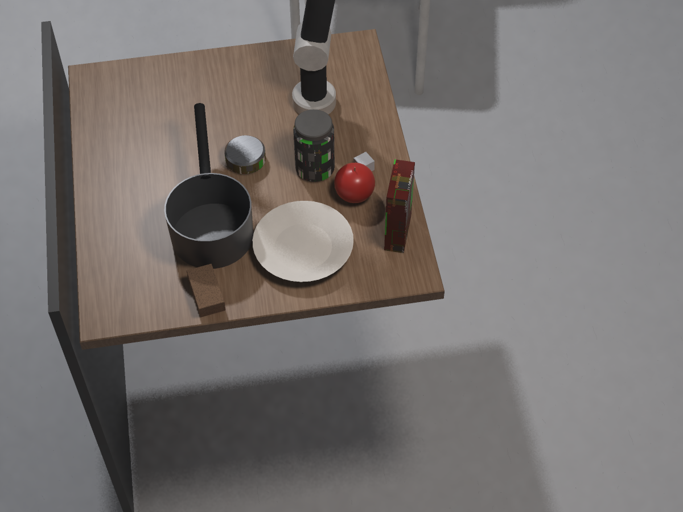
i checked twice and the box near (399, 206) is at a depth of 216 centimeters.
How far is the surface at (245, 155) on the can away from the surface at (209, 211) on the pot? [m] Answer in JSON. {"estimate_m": 0.14}
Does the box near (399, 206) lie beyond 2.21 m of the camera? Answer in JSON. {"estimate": false}
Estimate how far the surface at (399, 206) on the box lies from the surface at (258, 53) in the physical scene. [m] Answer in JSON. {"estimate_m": 0.63}
